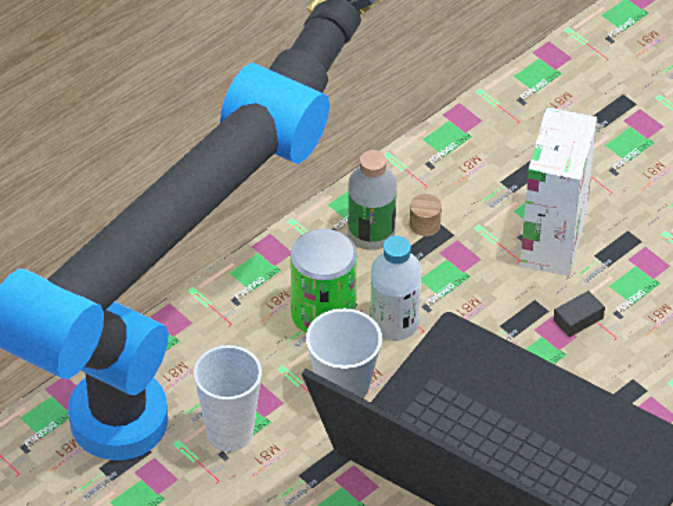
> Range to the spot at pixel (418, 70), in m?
Roughly 4.76 m.
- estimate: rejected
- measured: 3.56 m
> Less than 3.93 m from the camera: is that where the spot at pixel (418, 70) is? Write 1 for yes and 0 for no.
1
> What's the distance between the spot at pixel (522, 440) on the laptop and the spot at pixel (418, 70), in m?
Roughly 1.27 m.
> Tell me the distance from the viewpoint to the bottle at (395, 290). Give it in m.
Roughly 2.38 m.
